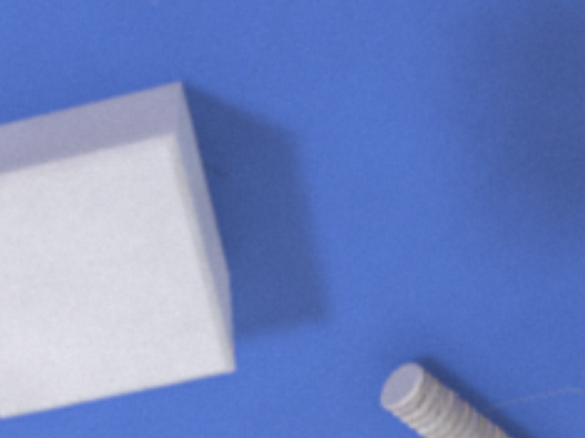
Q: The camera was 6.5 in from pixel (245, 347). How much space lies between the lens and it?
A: 6.5 in
